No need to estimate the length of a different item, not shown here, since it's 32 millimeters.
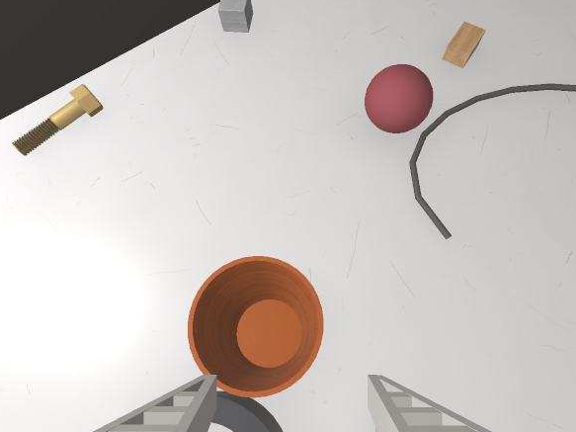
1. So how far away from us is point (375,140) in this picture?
352 millimeters
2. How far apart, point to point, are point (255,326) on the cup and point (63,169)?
237 millimeters
